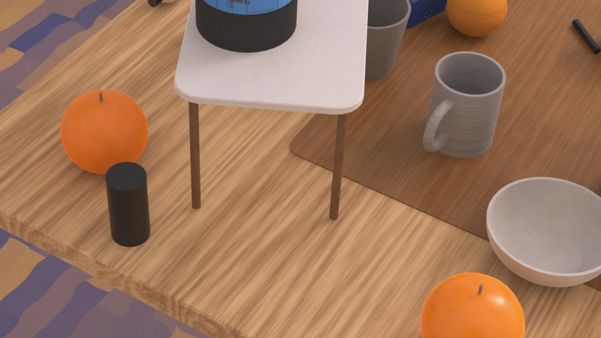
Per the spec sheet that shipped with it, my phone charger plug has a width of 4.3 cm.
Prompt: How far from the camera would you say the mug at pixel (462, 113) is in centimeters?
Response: about 107.2 cm

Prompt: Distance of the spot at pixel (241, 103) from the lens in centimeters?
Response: about 93.2 cm

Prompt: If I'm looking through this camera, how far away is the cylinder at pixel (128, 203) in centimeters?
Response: about 97.5 cm

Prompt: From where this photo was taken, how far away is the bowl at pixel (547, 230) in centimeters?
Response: about 104.2 cm

